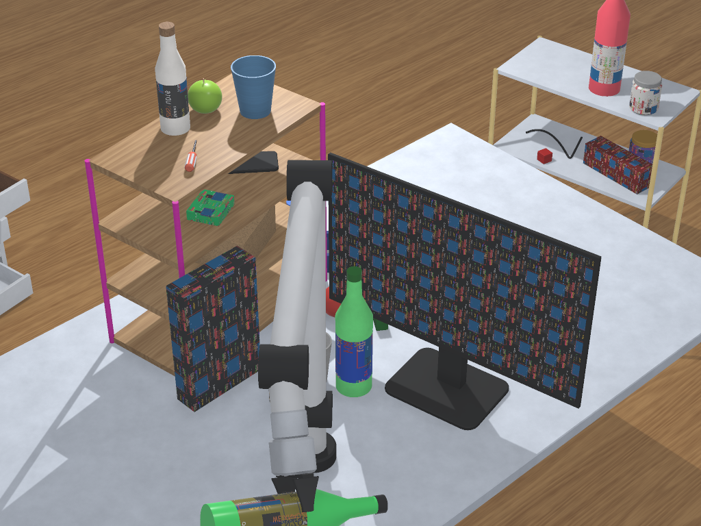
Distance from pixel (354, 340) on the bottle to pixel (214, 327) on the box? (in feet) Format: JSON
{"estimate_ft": 0.9}
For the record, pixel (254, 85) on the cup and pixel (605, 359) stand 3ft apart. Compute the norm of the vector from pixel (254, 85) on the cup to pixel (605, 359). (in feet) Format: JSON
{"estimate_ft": 3}
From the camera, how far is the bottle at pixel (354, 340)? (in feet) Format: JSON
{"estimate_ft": 8.8}
